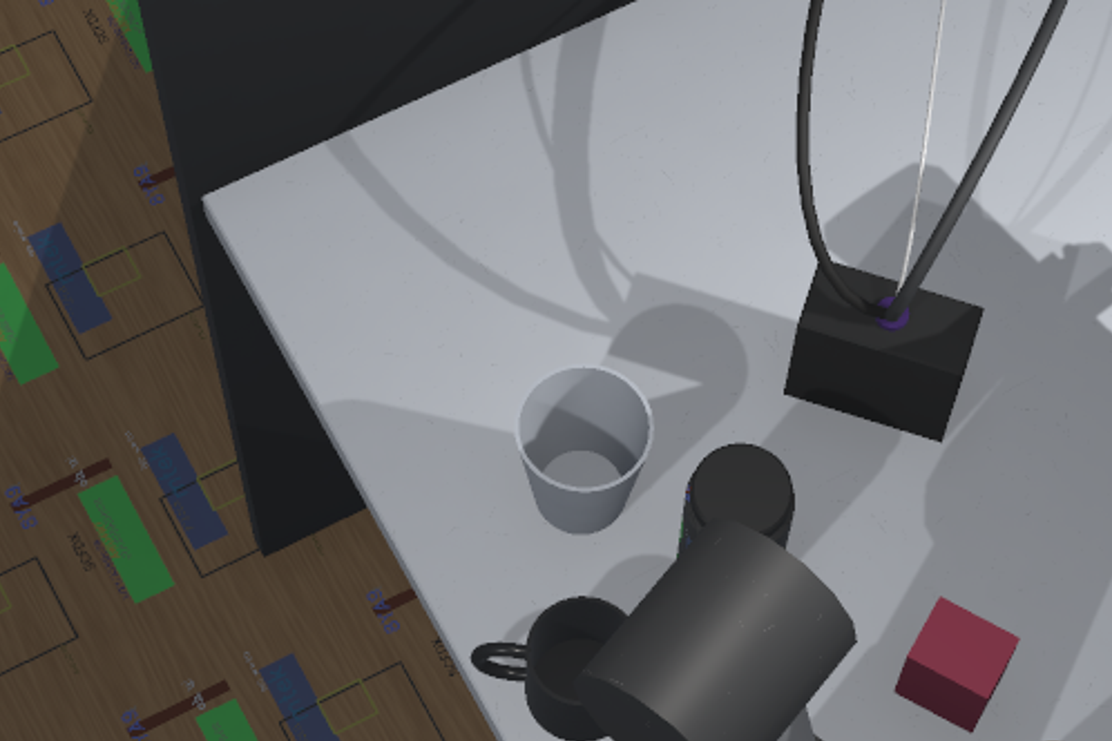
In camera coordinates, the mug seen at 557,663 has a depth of 2.12 m.
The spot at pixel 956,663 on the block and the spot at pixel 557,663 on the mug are 0.27 m apart.
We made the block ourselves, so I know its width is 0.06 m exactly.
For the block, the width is 0.06 m.
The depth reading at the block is 2.06 m.
